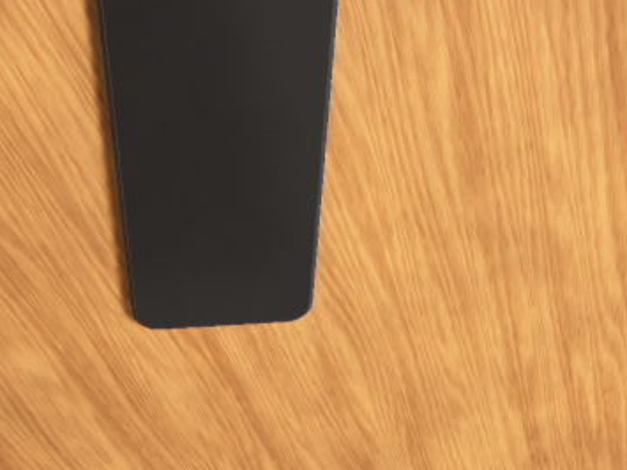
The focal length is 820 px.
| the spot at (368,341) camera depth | 381 millimetres |
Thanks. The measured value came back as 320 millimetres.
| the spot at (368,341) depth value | 320 millimetres |
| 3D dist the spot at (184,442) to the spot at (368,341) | 91 millimetres |
